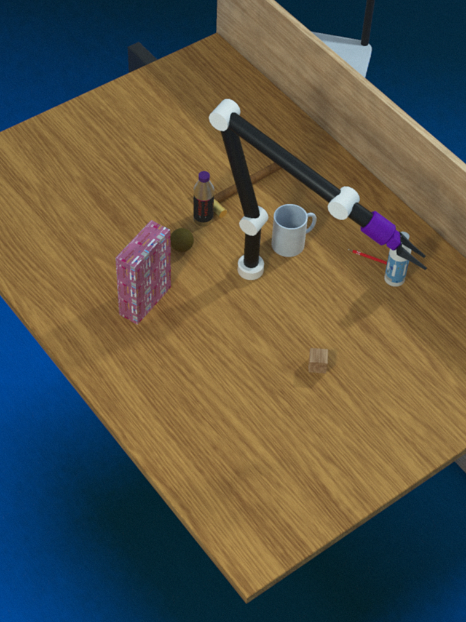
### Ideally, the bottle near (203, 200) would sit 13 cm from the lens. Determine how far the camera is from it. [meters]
3.35 metres

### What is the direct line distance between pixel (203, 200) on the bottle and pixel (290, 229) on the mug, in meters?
0.25 metres

